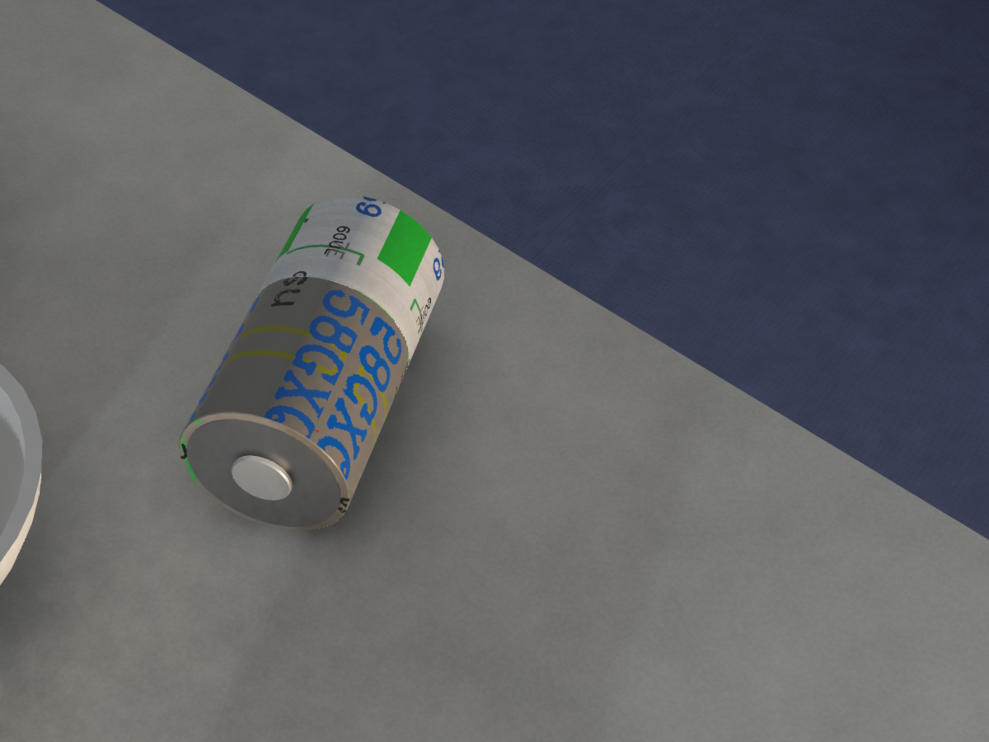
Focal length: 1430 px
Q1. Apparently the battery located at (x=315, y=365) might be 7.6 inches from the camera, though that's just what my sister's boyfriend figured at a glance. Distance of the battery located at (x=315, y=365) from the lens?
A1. That's 10.2 inches.

